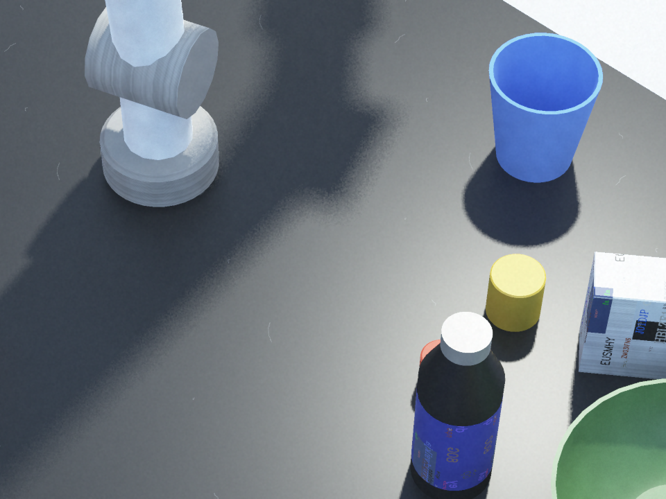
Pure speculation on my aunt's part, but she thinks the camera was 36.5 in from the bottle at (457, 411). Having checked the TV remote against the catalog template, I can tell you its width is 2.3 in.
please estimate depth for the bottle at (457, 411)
Approx. 44.3 in.

